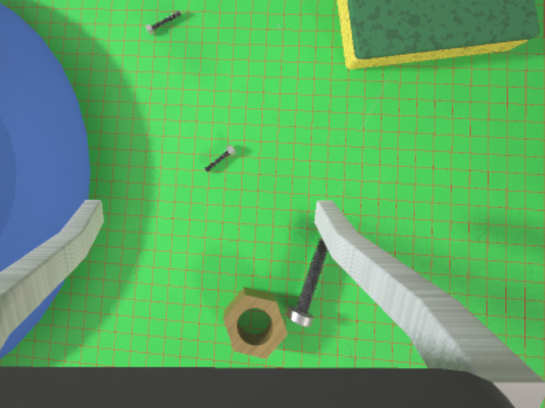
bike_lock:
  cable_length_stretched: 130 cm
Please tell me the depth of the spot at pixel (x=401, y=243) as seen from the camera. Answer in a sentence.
The distance from the camera to the spot at pixel (x=401, y=243) is 24.8 cm.

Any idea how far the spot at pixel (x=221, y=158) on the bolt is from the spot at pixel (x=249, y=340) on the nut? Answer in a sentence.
The distance from the spot at pixel (x=221, y=158) on the bolt to the spot at pixel (x=249, y=340) on the nut is 10.8 cm.

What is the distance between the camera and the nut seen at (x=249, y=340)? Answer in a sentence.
The nut seen at (x=249, y=340) is at a depth of 23.2 cm.

